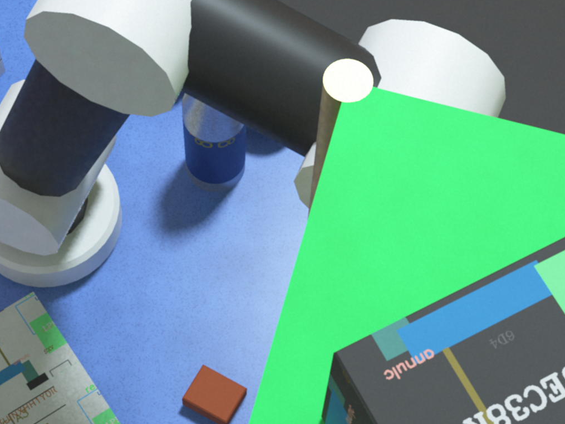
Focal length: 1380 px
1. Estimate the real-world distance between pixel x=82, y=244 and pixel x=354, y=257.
Around 56.2 centimeters, point to point.
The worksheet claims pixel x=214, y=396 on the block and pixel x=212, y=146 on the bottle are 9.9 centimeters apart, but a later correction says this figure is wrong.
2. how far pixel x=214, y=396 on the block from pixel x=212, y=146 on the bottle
Straight line: 18.9 centimeters.
